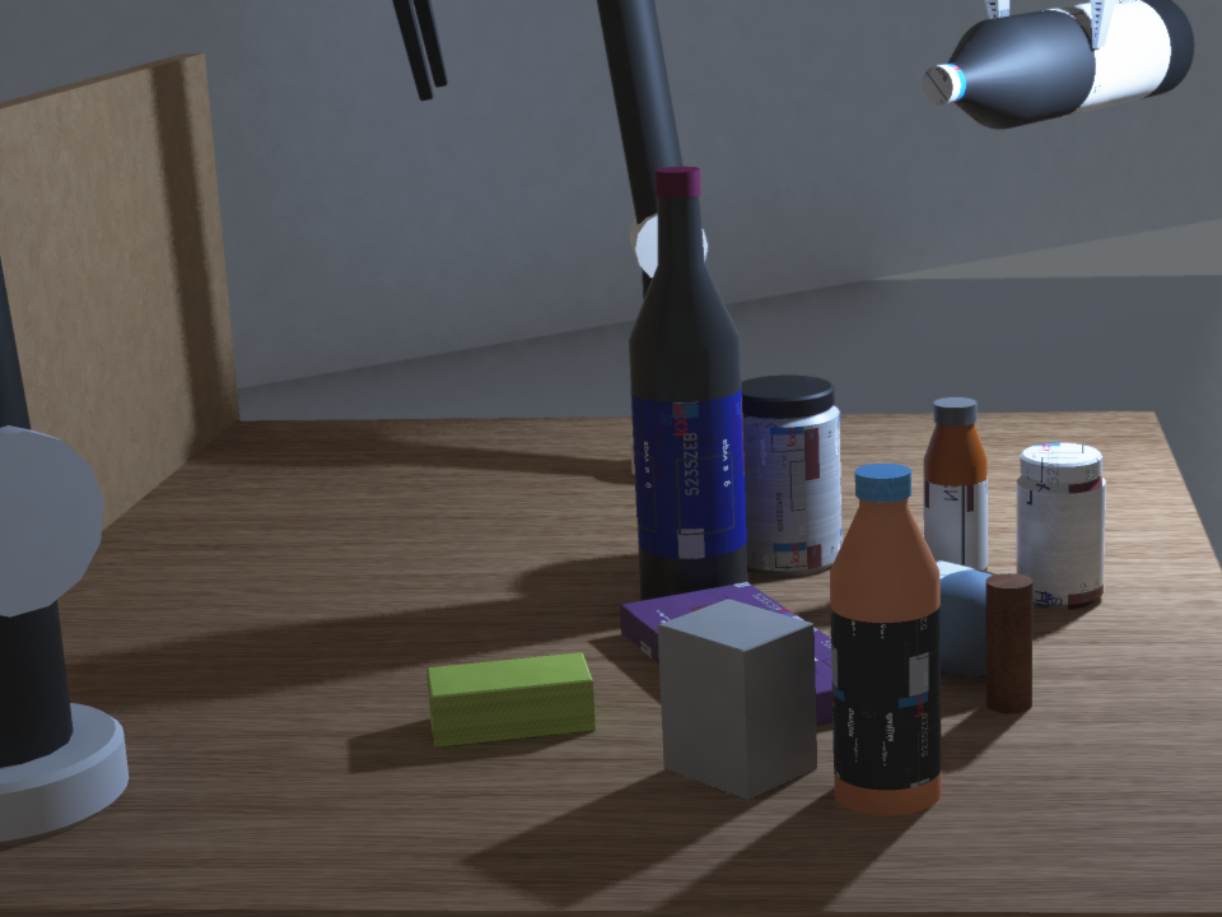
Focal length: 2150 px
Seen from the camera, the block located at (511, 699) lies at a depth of 1269mm.
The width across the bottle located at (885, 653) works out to 58mm.
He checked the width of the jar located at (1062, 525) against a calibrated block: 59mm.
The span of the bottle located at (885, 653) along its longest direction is 191mm.
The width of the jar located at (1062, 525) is 59mm.
